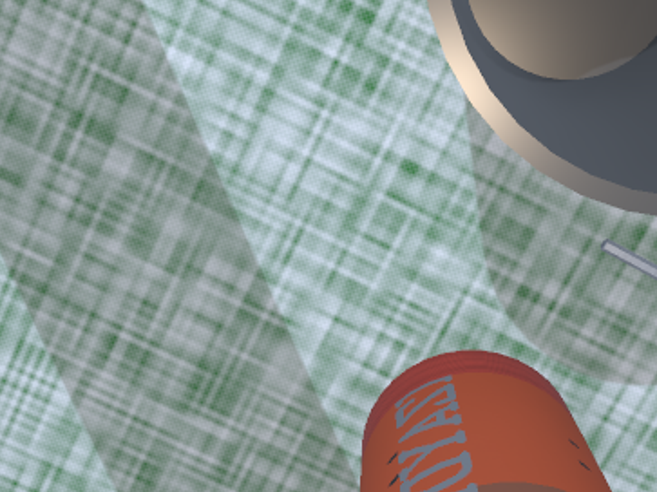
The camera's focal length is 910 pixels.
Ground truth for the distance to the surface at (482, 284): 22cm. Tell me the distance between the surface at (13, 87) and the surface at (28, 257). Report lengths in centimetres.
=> 4.1
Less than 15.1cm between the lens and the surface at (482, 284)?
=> nope
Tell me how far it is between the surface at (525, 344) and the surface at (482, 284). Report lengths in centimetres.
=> 1.9
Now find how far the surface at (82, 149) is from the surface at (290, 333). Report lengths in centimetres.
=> 6.7
